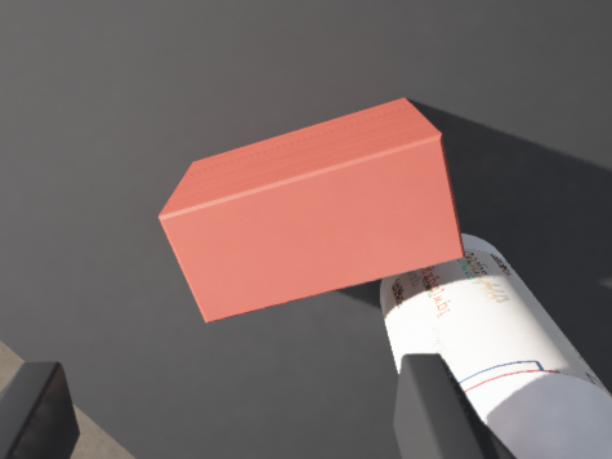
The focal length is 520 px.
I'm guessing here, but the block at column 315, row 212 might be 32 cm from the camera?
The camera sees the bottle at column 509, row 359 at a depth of 15 cm.
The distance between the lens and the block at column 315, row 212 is 15 cm.
